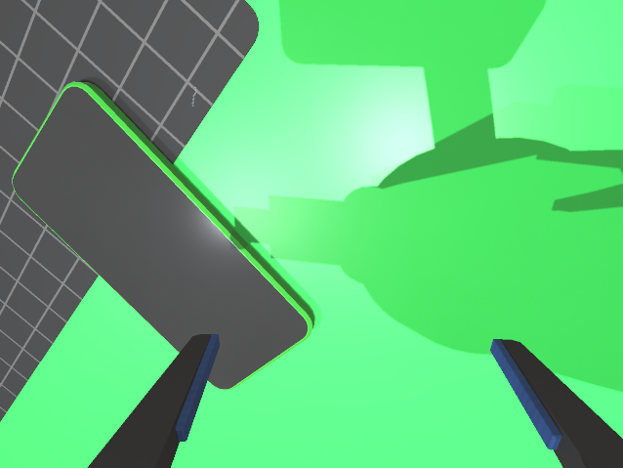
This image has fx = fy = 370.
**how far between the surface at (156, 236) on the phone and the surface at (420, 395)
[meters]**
0.152

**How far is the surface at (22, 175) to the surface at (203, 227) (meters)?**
0.097

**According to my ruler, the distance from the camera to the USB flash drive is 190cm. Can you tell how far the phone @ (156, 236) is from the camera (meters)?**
0.175

